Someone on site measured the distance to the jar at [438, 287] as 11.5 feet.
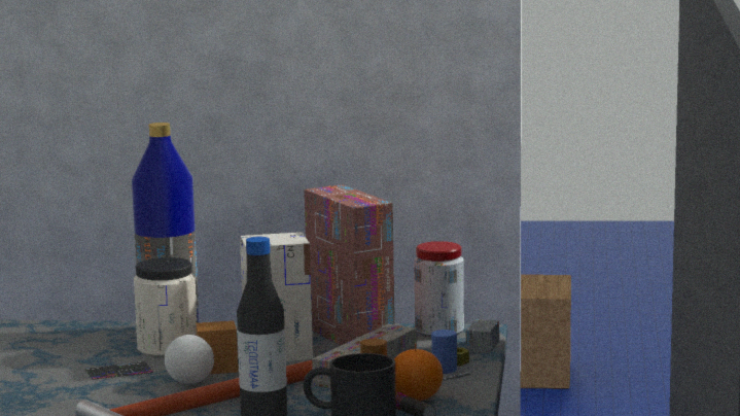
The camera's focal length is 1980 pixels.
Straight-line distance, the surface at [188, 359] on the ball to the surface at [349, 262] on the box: 1.2 feet.
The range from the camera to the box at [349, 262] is 11.2 feet.
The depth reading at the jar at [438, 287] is 11.5 feet.
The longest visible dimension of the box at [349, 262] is 0.9 feet.
